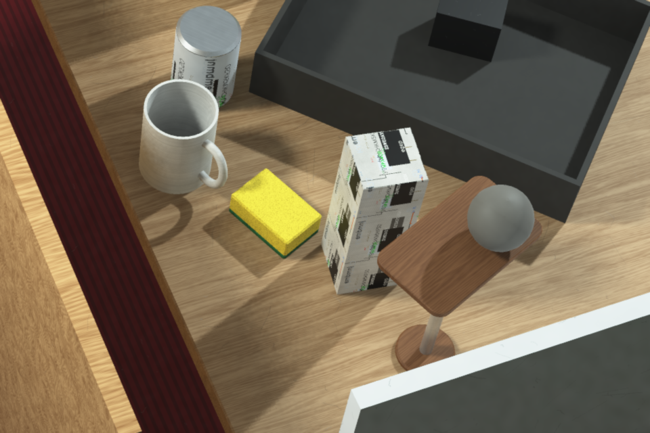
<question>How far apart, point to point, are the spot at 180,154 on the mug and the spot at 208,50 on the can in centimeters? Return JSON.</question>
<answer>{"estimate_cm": 13}</answer>
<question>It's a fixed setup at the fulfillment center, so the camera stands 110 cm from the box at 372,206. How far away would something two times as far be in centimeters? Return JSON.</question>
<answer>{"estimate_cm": 220}</answer>
